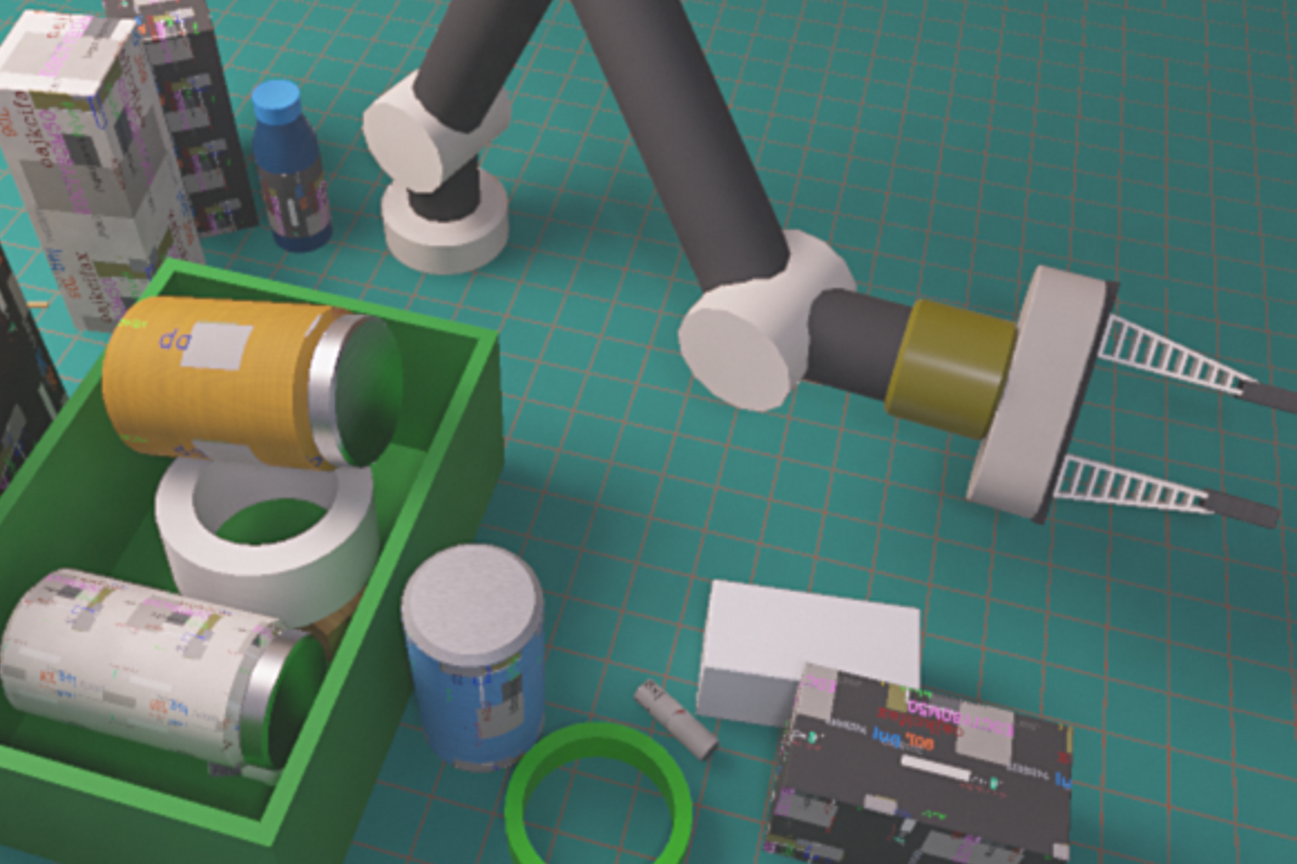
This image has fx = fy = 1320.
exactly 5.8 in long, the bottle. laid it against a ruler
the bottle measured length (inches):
5.8
